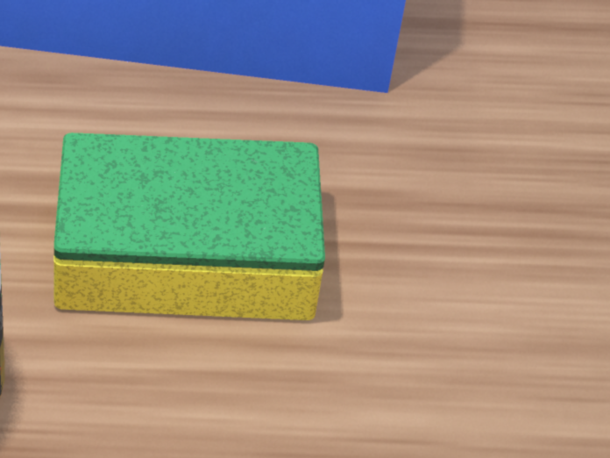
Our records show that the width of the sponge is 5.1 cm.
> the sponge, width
5.1 cm
